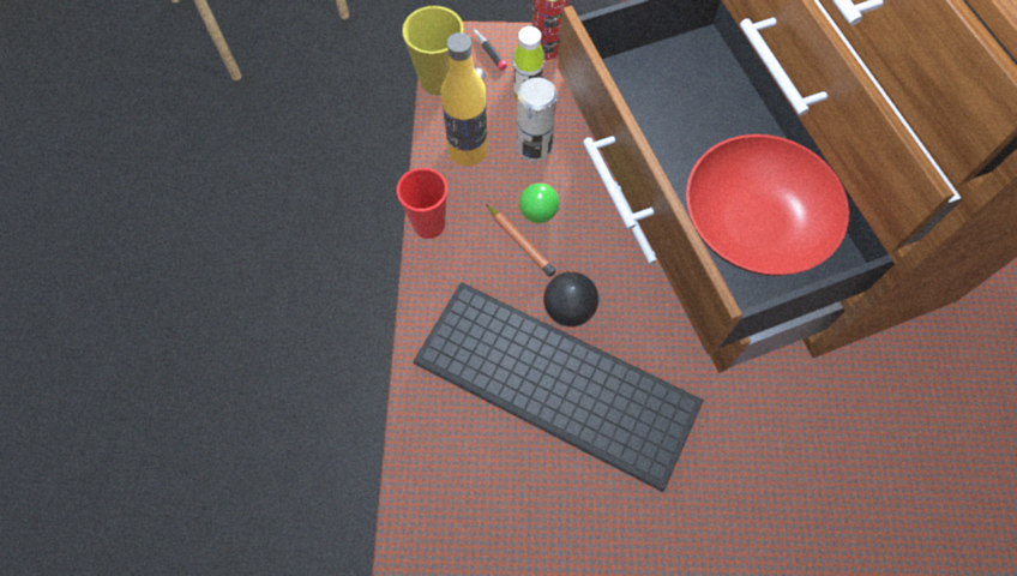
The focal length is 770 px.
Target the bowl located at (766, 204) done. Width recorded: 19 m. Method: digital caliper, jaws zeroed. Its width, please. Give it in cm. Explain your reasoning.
19 m can't be right, so I'll go by the picture.
Distance ~ 91.2 cm
Edges: (687, 185), (846, 225)
Span in the image = sqrt((846 - 687)**2 + (225 - 185)**2) = 164 px
Physical span = distance * span in the image / focal length = 91.2 * 164 / 770 = 19.4 cm
